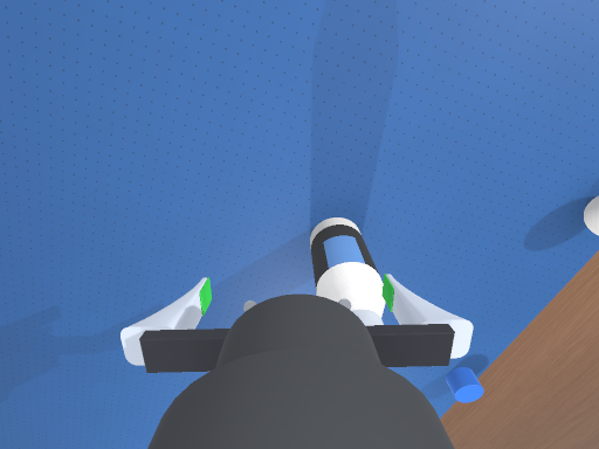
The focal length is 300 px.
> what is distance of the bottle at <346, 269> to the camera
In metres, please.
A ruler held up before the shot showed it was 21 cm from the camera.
0.21 metres.
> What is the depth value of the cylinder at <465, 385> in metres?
0.369 metres.
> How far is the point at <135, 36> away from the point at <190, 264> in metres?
0.198 metres.
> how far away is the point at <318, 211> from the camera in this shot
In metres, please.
0.281 metres.
